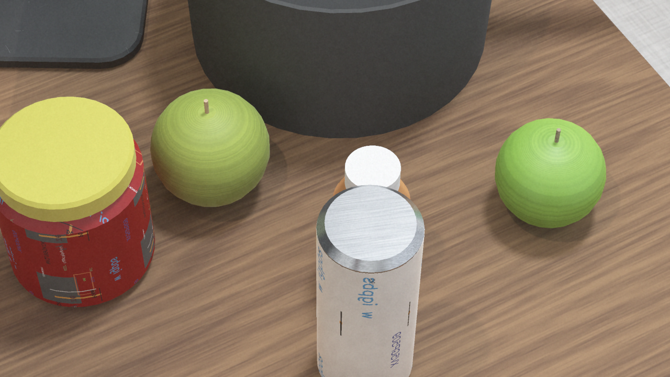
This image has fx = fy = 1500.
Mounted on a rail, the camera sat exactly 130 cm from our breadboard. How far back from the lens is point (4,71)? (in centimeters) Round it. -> I'd say 97 cm.
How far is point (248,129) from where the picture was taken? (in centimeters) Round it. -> Looks like 87 cm.
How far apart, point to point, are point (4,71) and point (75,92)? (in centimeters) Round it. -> Around 5 cm, point to point.
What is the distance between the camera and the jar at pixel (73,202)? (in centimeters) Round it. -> Somewhere near 78 cm.
